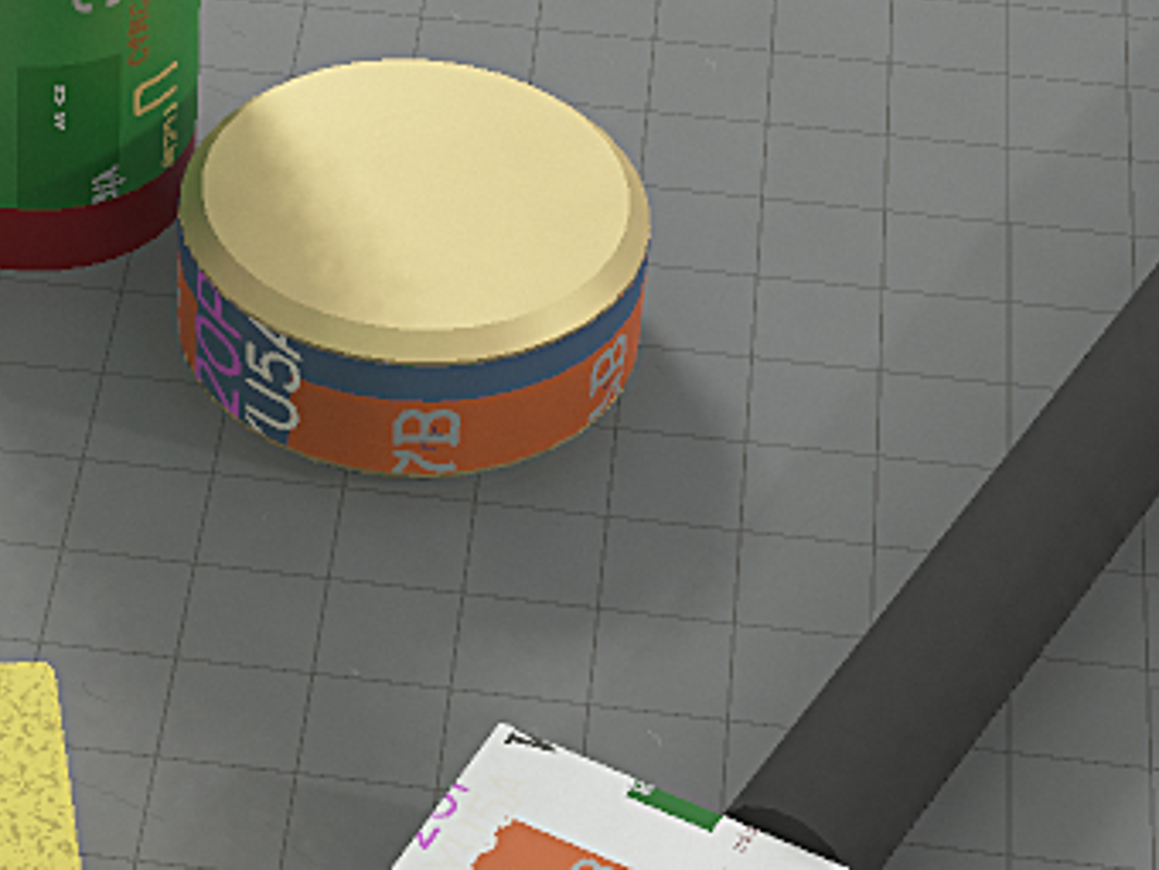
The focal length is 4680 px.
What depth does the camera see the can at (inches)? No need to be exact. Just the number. 32
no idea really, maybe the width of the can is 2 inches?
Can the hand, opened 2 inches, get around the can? no
